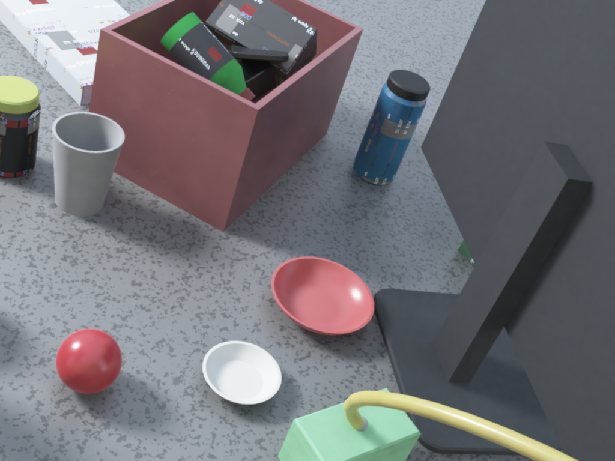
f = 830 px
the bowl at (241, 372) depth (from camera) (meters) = 0.803
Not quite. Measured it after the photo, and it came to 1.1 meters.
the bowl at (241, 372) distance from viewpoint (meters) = 1.1
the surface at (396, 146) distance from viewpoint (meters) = 1.483
